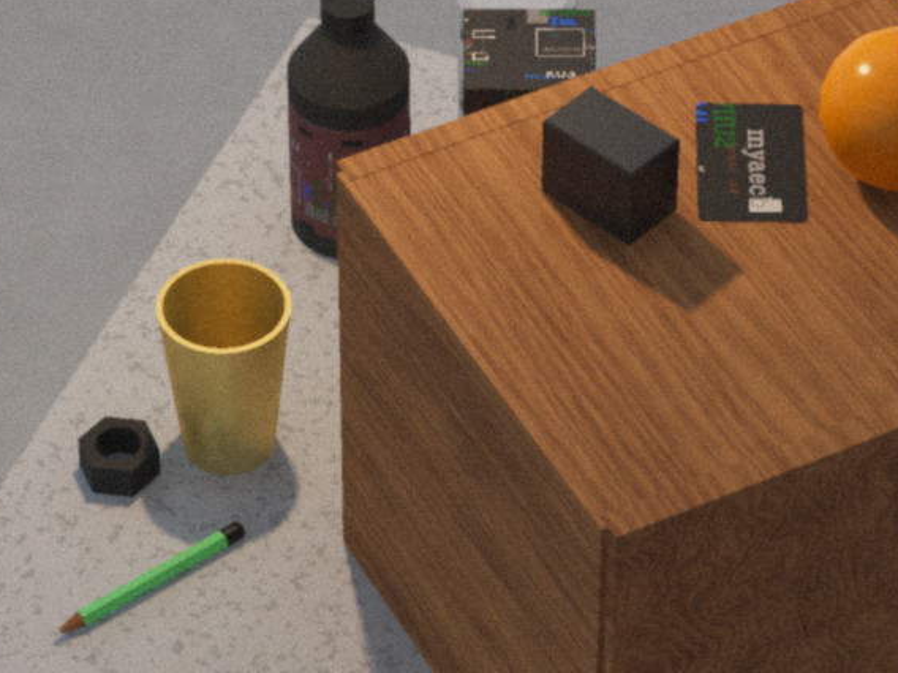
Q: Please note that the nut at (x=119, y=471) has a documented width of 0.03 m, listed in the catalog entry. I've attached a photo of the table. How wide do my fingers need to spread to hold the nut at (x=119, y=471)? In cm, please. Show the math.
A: Physical size = 3.0 cm (your figure)
So the width is 3.0 cm.
